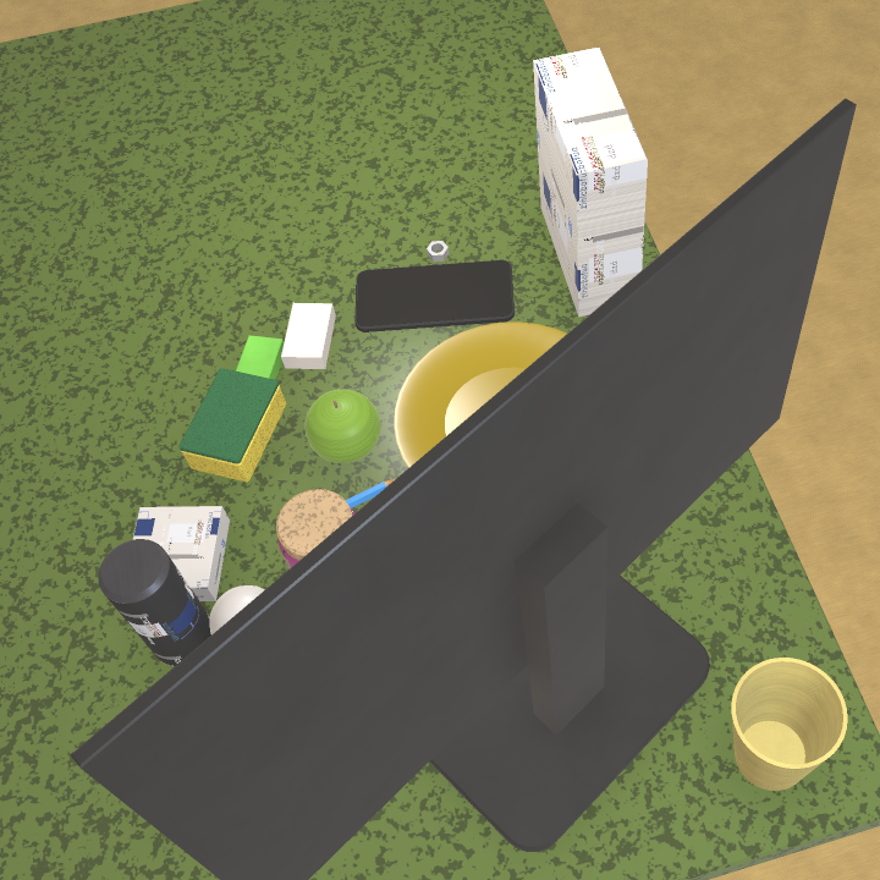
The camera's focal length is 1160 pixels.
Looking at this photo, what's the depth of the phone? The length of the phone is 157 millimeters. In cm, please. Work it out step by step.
Physical size ≈ 15.7 cm (your figure)
Opposite edges: (355, 301), (513, 290)
Apparent size = √((513 − 355)² + (301 − 290)²) = 158 px
Distance = focal length × physical size / apparent size = 1160 × 15.7 / 158 = 115.3 cm
